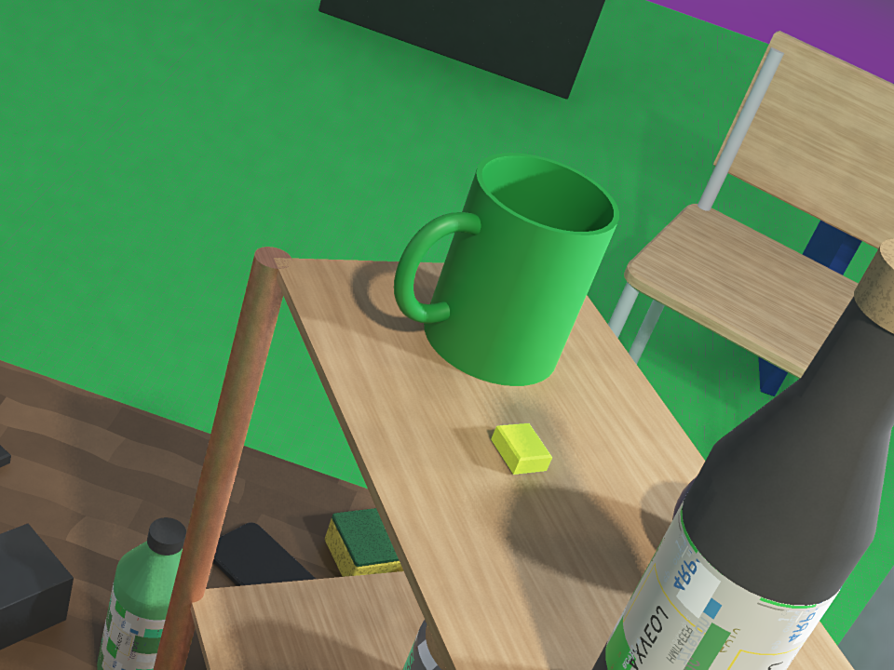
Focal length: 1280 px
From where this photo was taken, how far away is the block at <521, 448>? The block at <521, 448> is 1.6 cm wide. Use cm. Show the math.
True size = 1.6 cm (from the question)
Endpoints: (504, 459), (537, 437)
Size in the image = √((537 − 504)² + (459 − 437)²) = 40 px
Depth = focal length × true size / size in the image = 1280 × 1.6 / 40 = 51.2 cm
